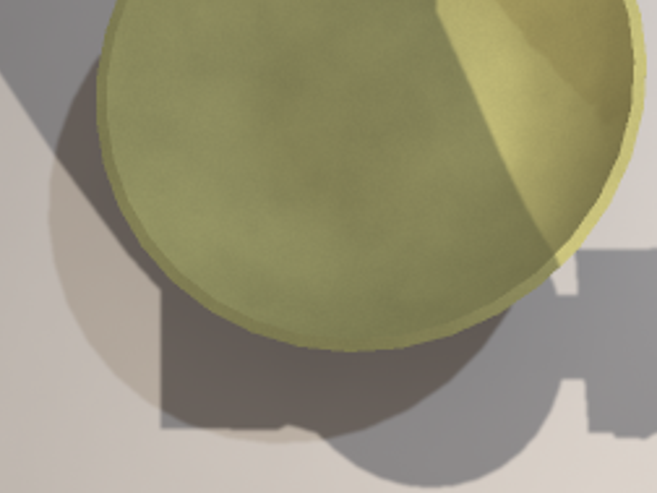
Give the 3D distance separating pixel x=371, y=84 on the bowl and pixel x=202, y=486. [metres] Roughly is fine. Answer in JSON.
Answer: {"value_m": 0.13}
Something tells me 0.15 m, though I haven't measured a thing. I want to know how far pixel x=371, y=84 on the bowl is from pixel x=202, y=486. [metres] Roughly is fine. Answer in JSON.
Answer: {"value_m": 0.13}
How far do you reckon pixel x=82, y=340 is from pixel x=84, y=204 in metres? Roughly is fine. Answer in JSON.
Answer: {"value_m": 0.04}
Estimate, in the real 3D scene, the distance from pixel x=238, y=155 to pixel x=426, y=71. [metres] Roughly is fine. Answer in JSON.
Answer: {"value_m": 0.06}
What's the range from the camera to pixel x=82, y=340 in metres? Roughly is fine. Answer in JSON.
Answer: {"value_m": 0.21}
